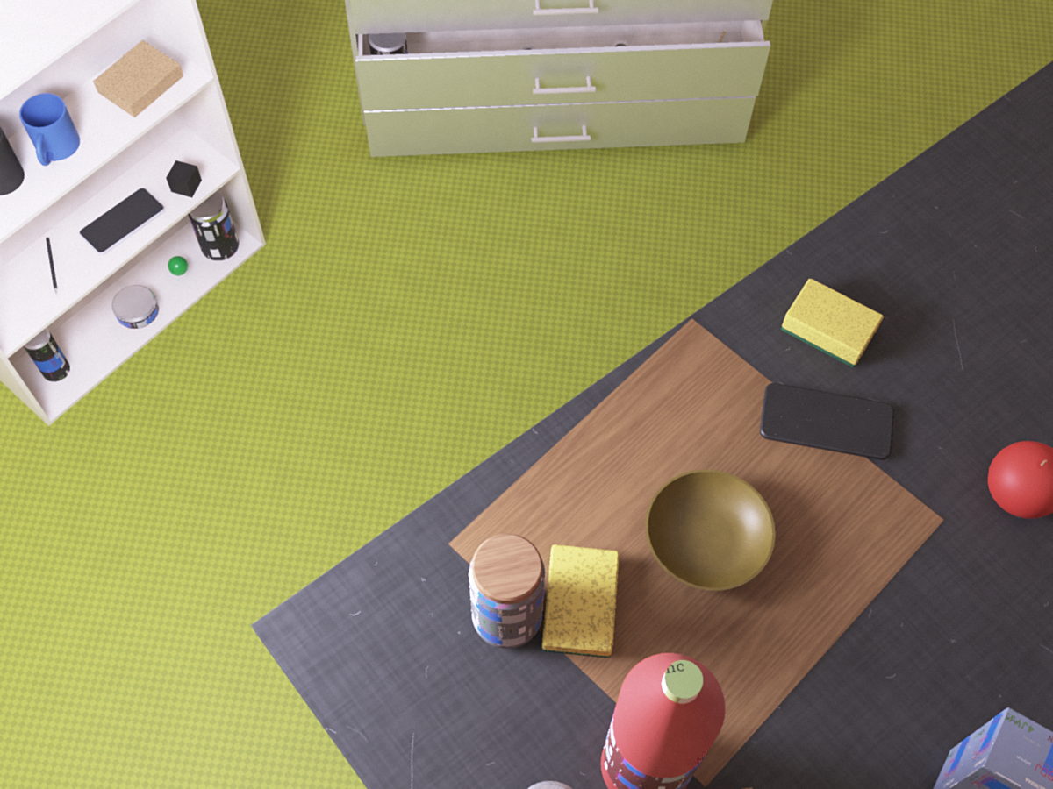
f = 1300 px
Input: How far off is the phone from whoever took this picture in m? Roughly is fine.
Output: 1.5 m
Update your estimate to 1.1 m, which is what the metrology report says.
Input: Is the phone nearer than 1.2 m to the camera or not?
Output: yes
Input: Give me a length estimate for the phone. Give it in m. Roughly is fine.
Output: 0.1 m
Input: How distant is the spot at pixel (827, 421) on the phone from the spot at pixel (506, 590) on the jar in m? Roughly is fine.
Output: 0.3 m
